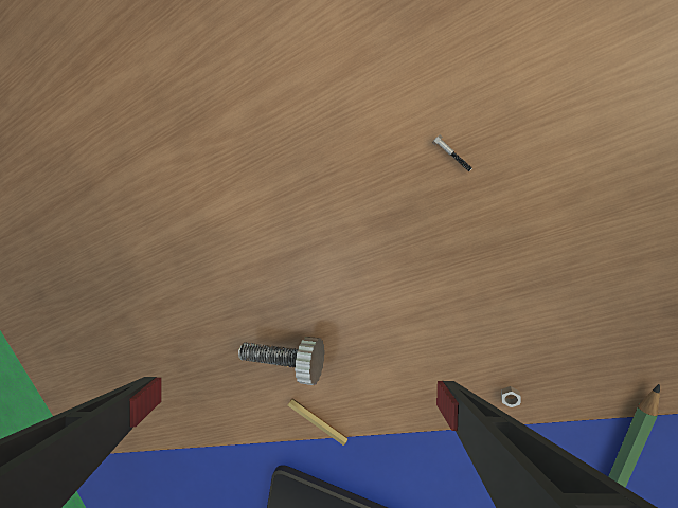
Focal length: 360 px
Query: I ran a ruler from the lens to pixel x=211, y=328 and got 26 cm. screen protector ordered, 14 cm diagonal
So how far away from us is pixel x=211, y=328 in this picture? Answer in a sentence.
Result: The distance from the camera to pixel x=211, y=328 is 26 cm.
